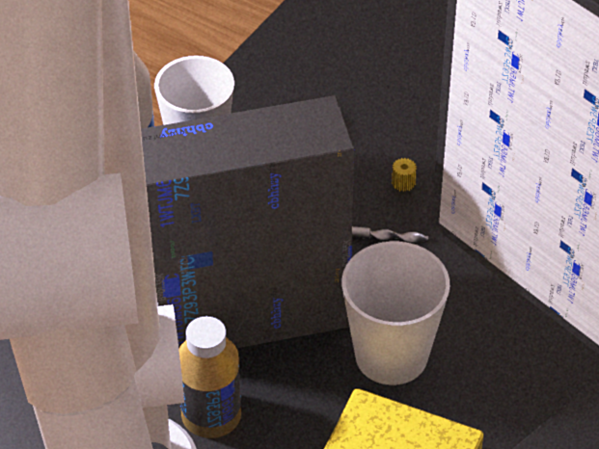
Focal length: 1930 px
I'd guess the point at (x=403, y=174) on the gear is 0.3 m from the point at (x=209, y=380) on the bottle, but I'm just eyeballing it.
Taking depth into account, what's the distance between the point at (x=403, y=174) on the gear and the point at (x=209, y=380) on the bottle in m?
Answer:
0.31
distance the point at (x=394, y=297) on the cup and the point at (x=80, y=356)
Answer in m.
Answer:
0.71
